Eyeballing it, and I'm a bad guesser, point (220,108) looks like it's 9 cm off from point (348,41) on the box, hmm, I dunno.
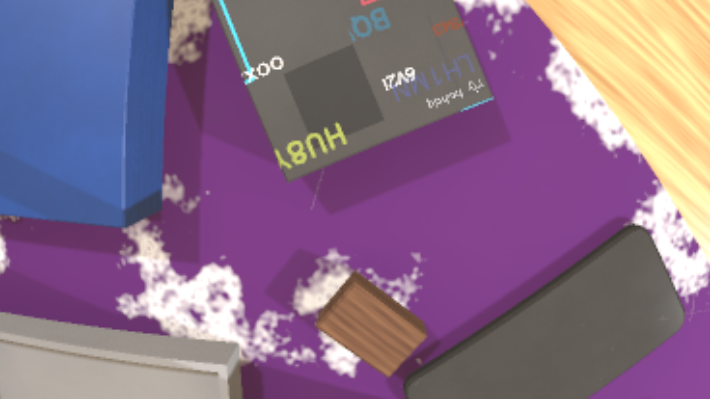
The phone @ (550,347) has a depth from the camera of 25 cm.
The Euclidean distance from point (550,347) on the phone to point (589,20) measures 17 cm.
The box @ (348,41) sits 20 cm from the camera.
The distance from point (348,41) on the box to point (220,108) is 8 cm.
